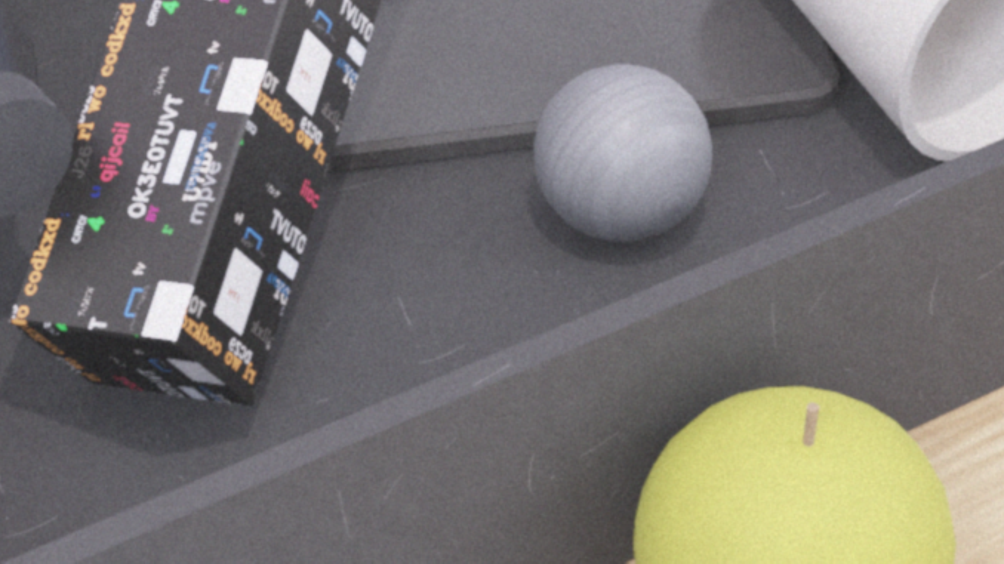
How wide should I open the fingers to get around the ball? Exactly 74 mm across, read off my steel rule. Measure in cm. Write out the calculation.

True span ≈ 7.4 cm, as given
No estimate is needed, so the answer is 7.4 cm.
